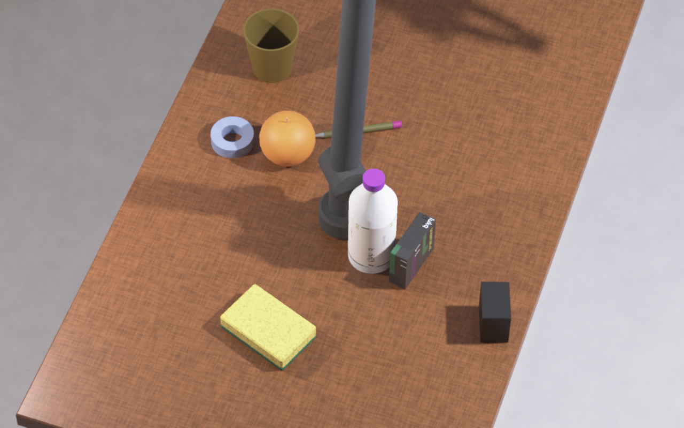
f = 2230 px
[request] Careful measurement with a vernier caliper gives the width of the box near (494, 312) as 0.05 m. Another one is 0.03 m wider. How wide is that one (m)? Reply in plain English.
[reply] That would be 0.08 m.
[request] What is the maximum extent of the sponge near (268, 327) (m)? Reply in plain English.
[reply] The span of the sponge near (268, 327) along its longest direction is 0.14 m.
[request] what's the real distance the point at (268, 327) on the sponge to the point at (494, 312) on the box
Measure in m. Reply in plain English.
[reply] As the crow flies, the point at (268, 327) on the sponge to the point at (494, 312) on the box is 0.36 m.
